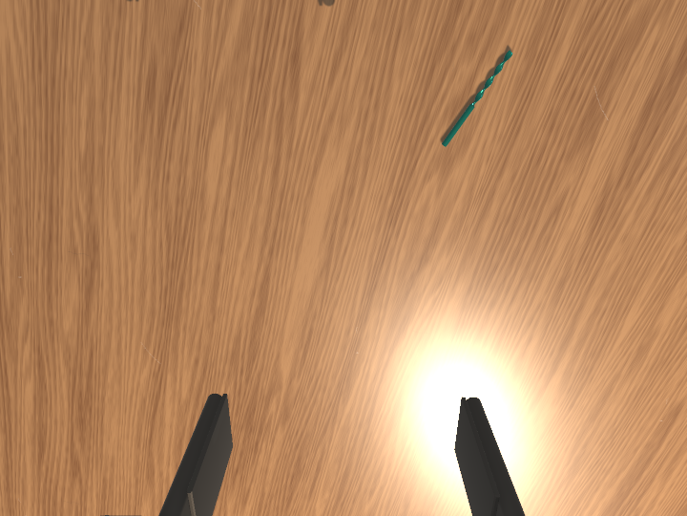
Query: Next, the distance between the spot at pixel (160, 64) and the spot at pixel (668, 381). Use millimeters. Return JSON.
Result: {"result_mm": 367}
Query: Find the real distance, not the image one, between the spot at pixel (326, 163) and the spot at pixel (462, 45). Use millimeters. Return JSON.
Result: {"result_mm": 92}
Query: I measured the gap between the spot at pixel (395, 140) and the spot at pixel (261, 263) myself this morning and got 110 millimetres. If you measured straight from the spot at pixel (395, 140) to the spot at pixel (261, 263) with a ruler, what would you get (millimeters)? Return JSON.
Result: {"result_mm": 110}
